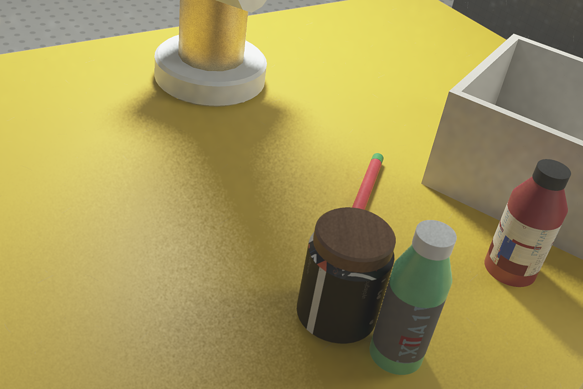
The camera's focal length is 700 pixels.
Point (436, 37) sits 1111 mm from the camera.
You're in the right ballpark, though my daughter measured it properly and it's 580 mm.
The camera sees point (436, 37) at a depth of 580 mm.
